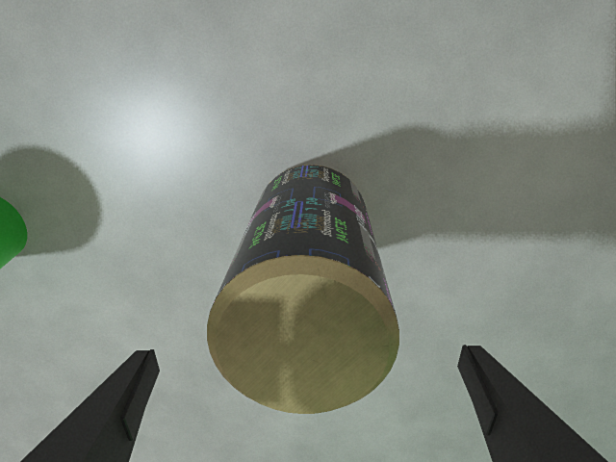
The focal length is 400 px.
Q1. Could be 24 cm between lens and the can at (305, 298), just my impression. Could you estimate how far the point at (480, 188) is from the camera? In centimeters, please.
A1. Close to 23.5 cm.

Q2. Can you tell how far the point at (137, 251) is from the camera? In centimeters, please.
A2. It's 26 cm away.

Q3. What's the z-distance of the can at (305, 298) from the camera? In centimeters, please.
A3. Looks like 12.6 cm.

